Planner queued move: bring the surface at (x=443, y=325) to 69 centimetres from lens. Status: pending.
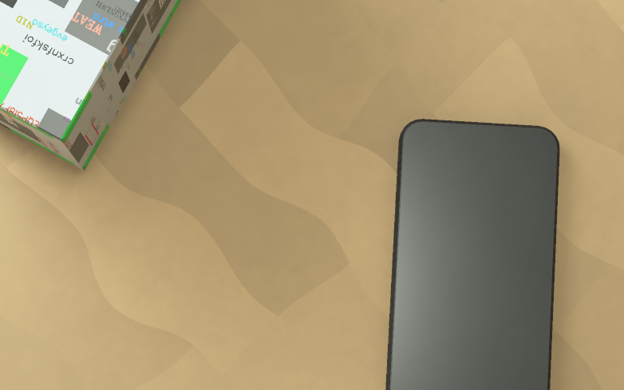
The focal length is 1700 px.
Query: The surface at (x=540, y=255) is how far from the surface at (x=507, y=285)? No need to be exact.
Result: 2 centimetres
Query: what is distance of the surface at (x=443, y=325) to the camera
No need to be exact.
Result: 81 centimetres
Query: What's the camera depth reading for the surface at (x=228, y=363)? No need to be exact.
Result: 81 centimetres
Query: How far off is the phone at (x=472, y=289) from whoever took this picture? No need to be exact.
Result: 81 centimetres
